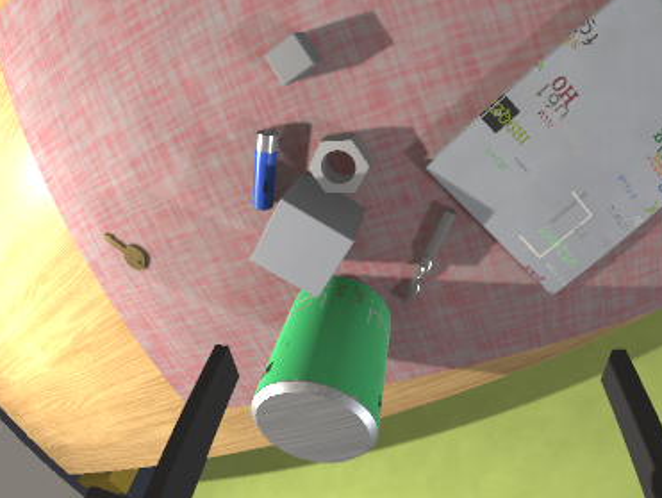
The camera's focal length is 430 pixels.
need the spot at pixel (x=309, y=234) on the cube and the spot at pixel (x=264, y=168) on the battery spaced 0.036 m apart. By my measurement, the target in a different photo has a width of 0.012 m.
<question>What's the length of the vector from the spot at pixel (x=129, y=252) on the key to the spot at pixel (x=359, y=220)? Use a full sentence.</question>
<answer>The distance from the spot at pixel (x=129, y=252) on the key to the spot at pixel (x=359, y=220) is 0.205 m.</answer>
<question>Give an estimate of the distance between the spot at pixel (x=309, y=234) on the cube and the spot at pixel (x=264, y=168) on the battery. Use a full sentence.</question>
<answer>The 3D distance between the spot at pixel (x=309, y=234) on the cube and the spot at pixel (x=264, y=168) on the battery comes to 0.056 m.</answer>
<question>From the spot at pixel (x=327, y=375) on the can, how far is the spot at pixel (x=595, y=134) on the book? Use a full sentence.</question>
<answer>Measured point to point, the spot at pixel (x=327, y=375) on the can and the spot at pixel (x=595, y=134) on the book are 0.206 m apart.</answer>
